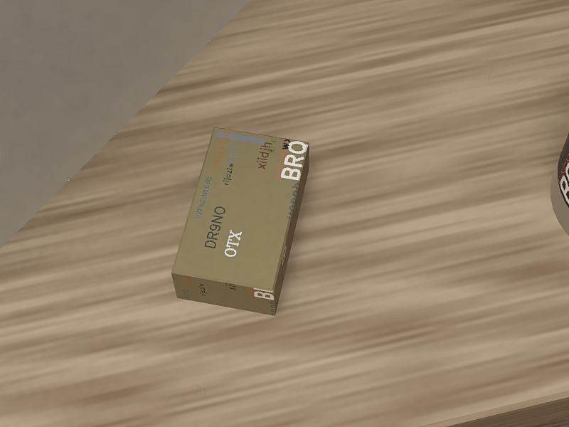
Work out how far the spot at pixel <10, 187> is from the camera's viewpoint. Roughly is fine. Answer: 42cm.
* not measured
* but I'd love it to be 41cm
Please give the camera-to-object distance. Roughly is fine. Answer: 42cm.
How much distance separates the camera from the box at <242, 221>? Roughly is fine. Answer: 42cm.
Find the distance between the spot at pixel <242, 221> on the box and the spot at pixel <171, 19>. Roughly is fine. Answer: 10cm.
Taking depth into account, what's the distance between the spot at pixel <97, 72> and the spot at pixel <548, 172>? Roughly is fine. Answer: 20cm.
